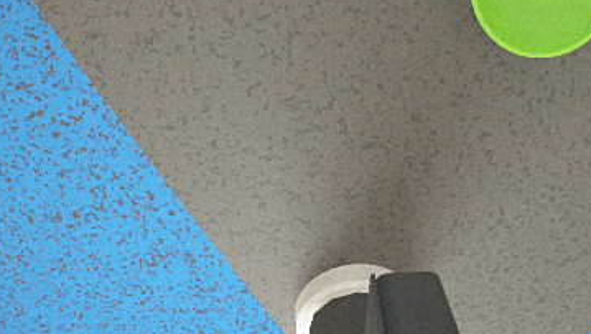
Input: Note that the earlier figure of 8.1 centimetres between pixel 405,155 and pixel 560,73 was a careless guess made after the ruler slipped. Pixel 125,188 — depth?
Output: 126.9 centimetres
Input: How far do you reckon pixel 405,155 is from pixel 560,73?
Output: 11.3 centimetres
